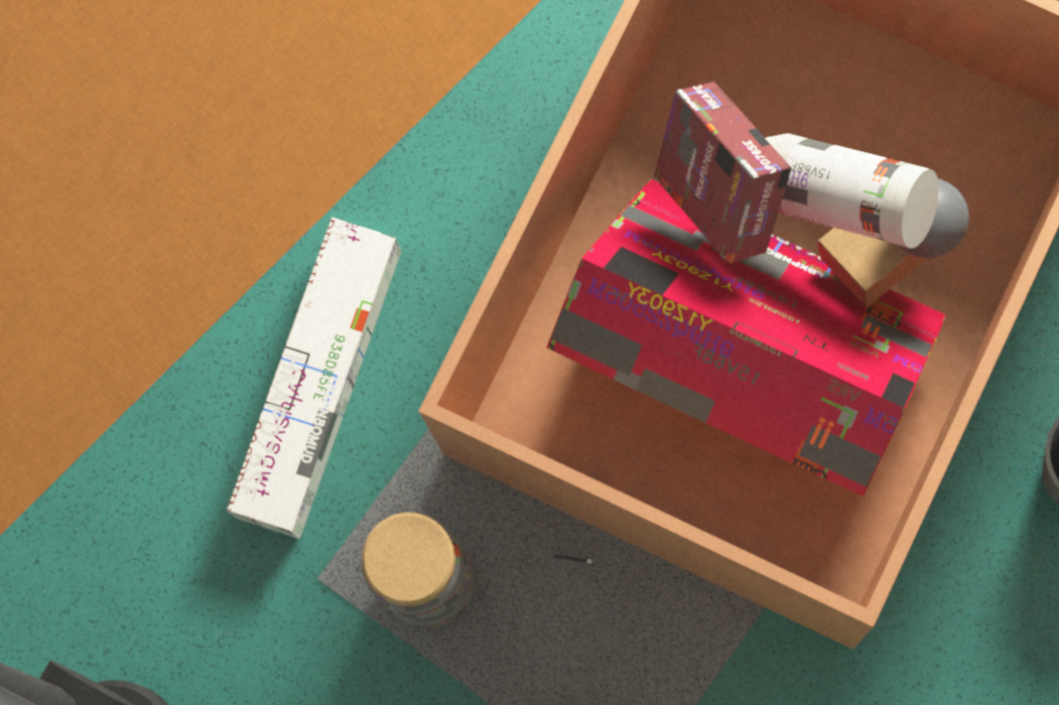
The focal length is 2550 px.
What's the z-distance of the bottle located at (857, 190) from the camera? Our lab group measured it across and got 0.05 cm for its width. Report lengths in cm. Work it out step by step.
0.05 cm can't be right, so I'll go by the picture.
True size ~ 4.8 cm
Edges: (837, 228), (856, 151)
Apparent size = sqrt((856 - 837)**2 + (228 - 151)**2) = 79 px
Distance = focal length * true size / apparent size = 2550 * 4.8 / 79 = 154.9 cm
